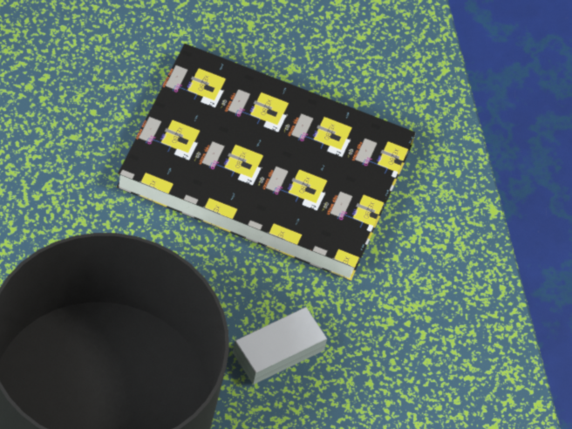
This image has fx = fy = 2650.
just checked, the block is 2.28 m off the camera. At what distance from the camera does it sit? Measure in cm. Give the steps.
Depth = 228.0 cm, as given
There's nothing to calculate: the depth is 228.0 cm.
